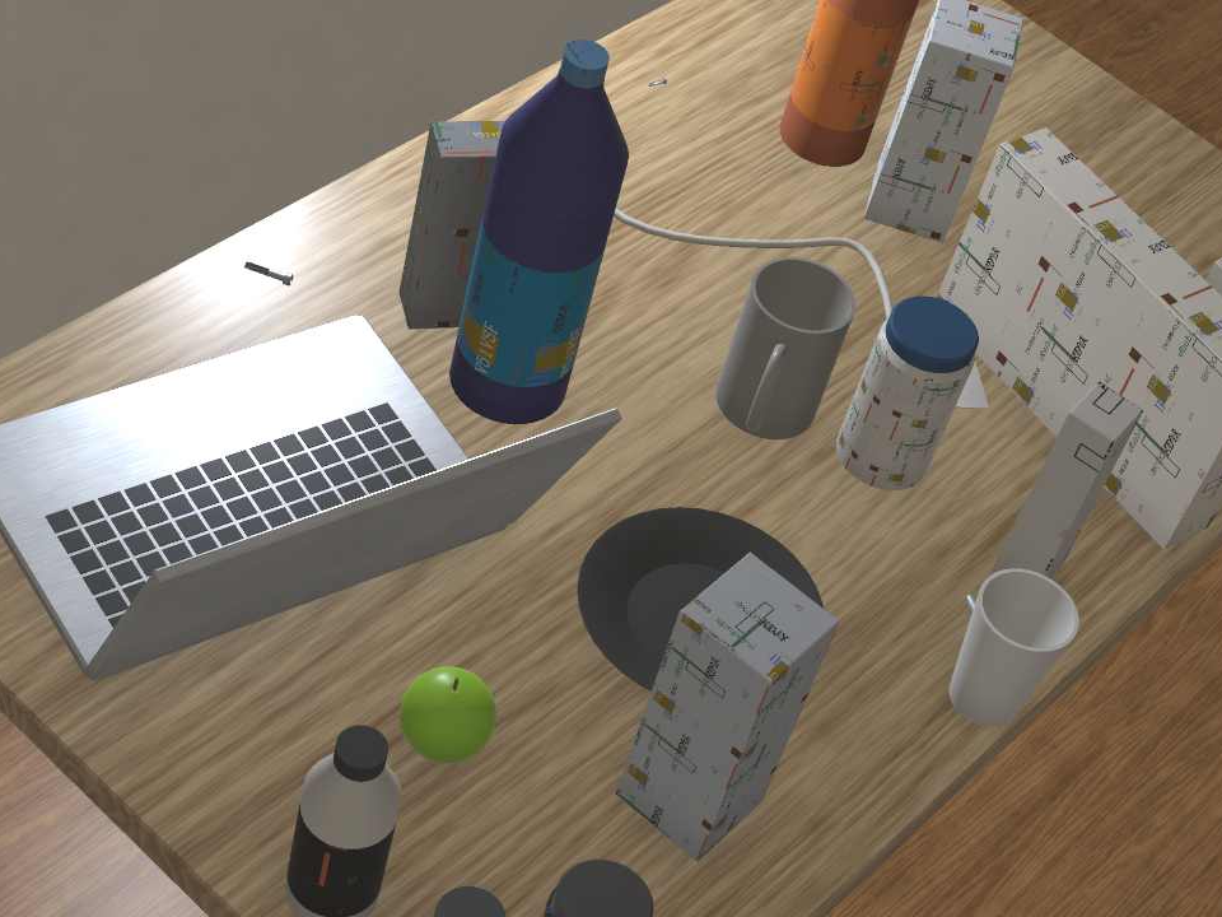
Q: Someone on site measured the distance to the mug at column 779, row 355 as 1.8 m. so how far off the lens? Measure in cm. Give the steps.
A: Depth = 180.0 cm (given)
There's nothing to calculate: the depth is 180.0 cm.
